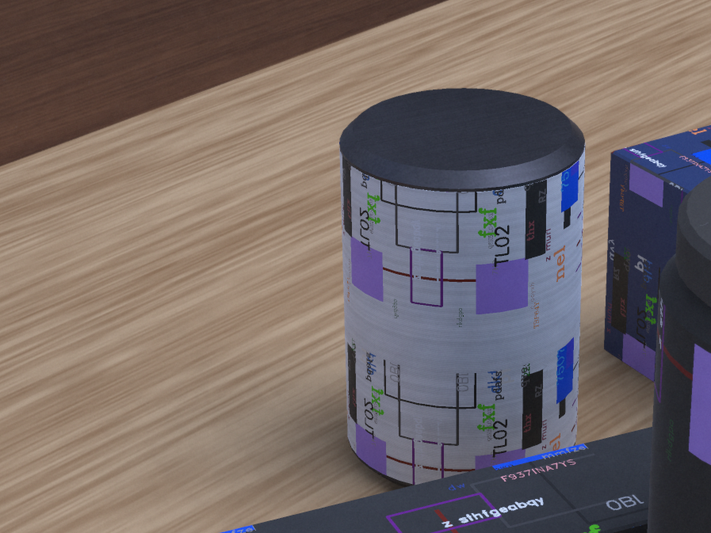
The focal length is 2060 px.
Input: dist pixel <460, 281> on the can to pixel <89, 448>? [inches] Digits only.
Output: 5.8
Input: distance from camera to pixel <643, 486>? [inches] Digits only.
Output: 22.3
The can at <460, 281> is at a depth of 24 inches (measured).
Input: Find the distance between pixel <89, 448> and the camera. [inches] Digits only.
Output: 26.8
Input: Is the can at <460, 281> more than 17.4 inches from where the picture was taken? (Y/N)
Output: Y
